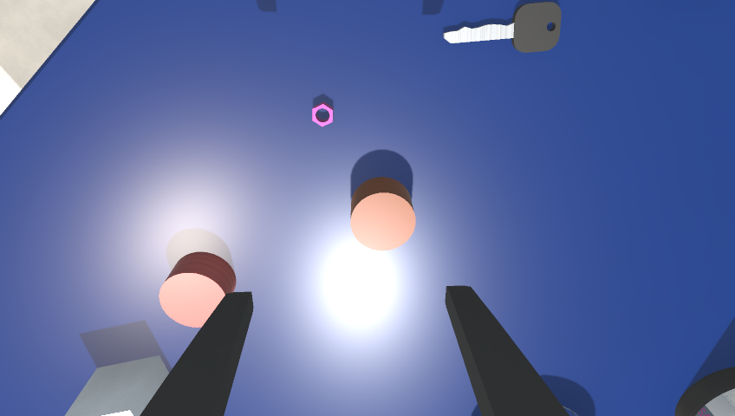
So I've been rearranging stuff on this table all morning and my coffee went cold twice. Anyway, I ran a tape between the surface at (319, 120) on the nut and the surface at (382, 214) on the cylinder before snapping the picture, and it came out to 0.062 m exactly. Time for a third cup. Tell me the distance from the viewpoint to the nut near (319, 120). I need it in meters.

approx. 0.256 m

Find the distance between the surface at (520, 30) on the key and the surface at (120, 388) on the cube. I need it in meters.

approx. 0.322 m

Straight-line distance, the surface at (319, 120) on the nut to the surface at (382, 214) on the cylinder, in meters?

0.062 m

